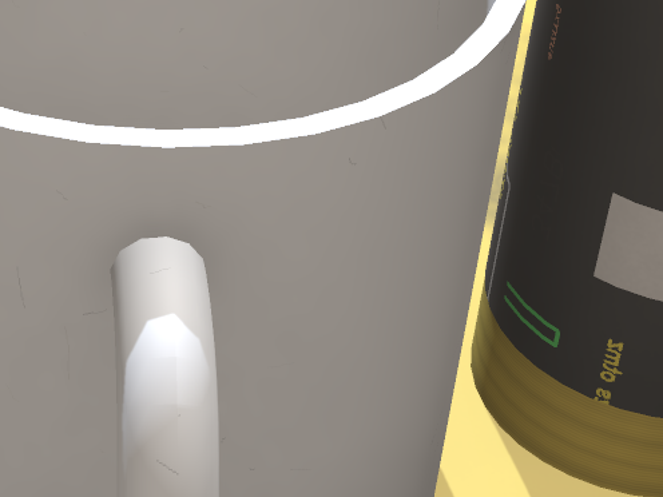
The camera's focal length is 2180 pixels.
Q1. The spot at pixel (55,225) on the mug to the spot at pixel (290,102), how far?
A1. 9.1cm.

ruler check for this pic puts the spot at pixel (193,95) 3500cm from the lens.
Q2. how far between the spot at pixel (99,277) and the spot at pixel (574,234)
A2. 8.3cm.

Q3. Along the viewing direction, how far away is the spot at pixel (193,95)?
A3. I think there's been a mix-up: it looks like 31.3cm, not 3500cm.

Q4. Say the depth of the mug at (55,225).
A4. 22.2cm.

